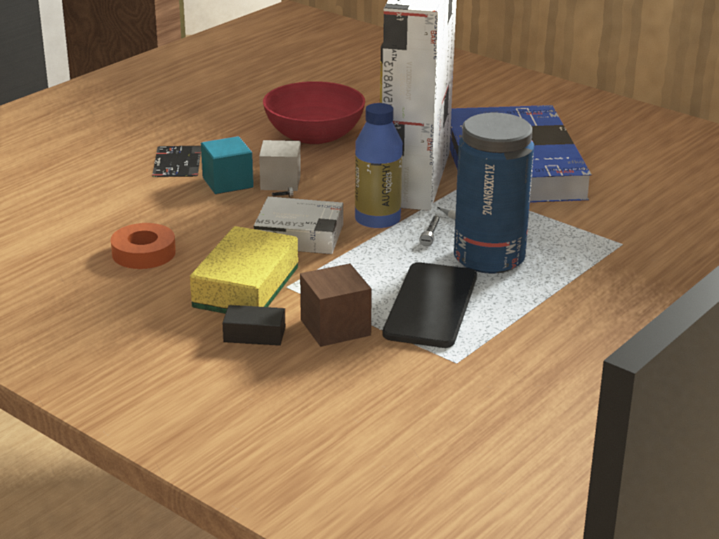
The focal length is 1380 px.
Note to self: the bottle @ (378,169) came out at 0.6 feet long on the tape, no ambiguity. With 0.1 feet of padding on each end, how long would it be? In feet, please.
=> 0.8 feet
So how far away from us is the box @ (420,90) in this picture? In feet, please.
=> 6.5 feet
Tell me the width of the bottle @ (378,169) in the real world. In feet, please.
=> 0.2 feet
